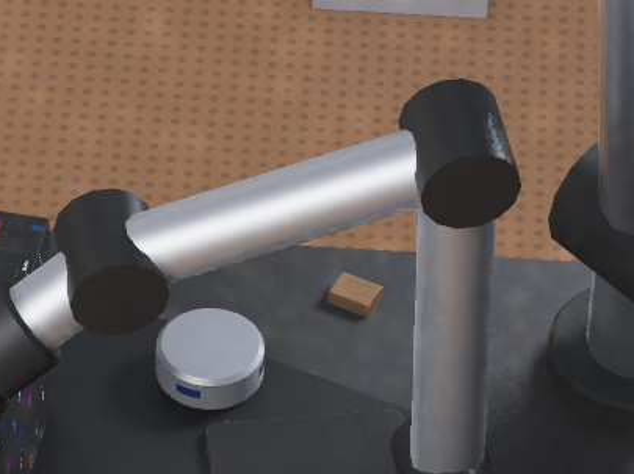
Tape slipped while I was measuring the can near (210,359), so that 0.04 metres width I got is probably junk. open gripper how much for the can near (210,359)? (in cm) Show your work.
Distance ≈ 367.1 cm
Edges: (157, 359), (263, 359)
Span in the image = 263 - 157 = 106 px
Focal length ≈ 4690 px
Real span = distance · span in the image / focal length = 367.1 · 106 / 4690 = 8.3 cm
